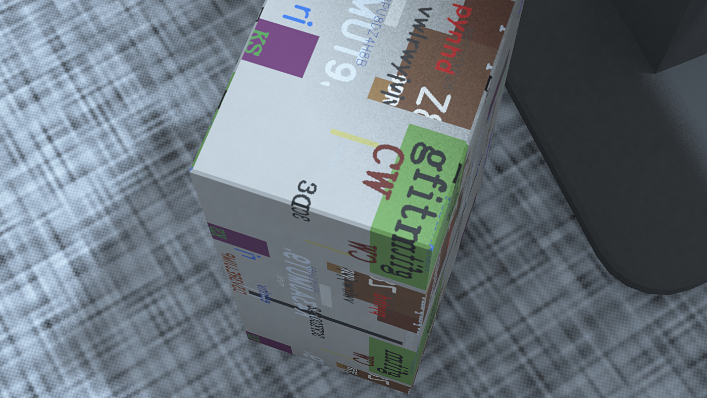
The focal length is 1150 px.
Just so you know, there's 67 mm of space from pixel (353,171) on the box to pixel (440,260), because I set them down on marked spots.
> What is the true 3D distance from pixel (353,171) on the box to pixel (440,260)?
67 mm
